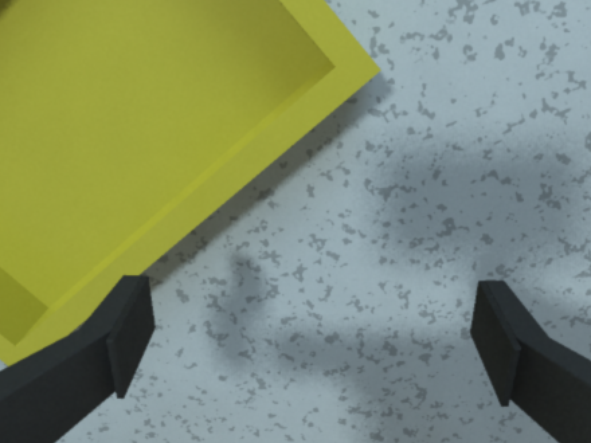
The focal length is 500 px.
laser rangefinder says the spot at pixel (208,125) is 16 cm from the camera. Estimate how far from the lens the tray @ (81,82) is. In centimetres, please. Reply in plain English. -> It's 15.6 centimeters away.
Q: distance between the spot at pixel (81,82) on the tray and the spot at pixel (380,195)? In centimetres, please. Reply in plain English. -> I get 10.4 centimeters.
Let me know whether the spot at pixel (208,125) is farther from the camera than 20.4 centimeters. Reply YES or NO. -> NO.
